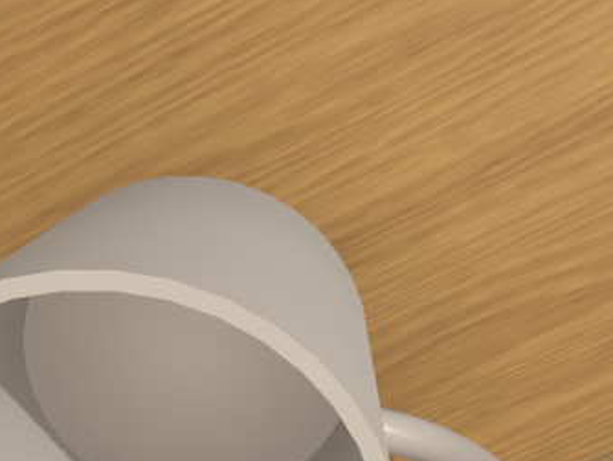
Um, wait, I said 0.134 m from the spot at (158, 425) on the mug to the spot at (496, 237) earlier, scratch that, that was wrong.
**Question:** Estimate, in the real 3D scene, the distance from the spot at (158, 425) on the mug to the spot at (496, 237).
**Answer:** 0.098 m

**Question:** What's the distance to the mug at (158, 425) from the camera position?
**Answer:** 0.196 m

